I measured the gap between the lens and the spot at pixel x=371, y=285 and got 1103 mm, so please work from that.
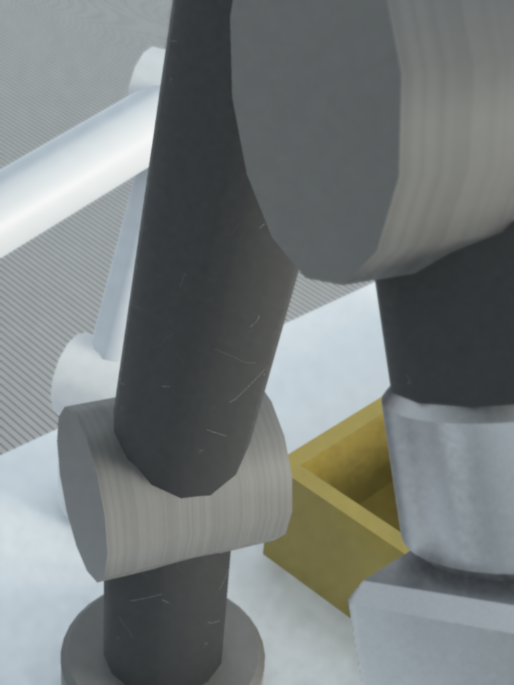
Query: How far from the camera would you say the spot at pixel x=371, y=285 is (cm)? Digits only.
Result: 110.3
